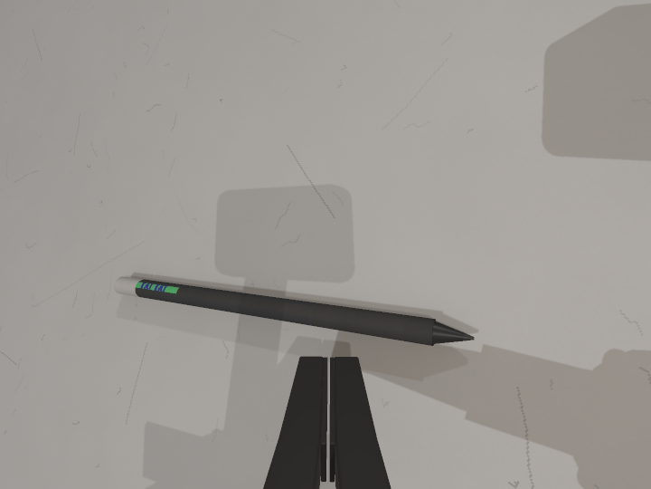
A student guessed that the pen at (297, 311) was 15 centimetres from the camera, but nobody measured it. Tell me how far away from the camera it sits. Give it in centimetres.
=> ~11 centimetres.
